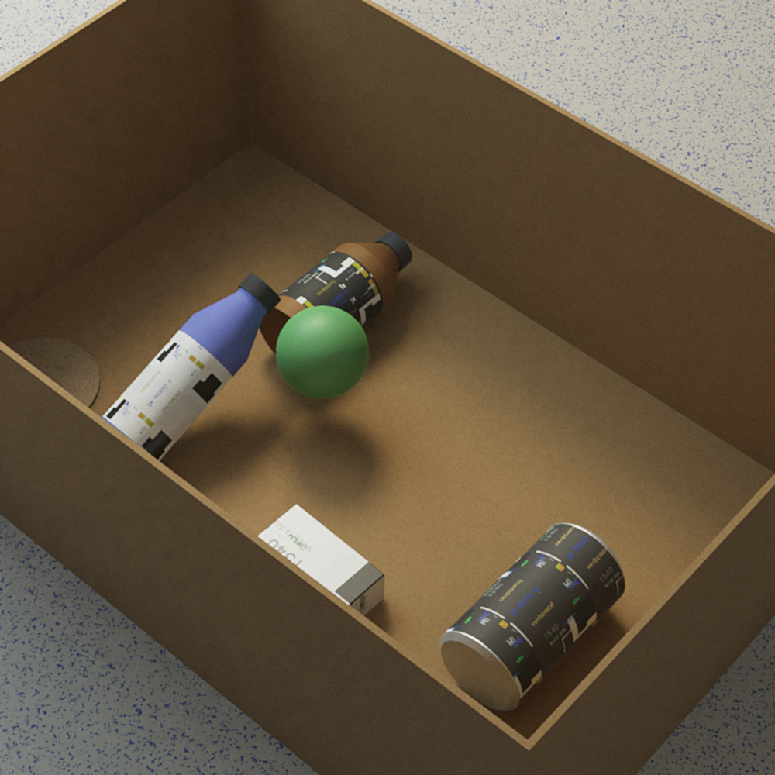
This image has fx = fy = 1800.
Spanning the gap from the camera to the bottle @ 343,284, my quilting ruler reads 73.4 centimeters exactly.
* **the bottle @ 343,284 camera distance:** 73.4 centimeters
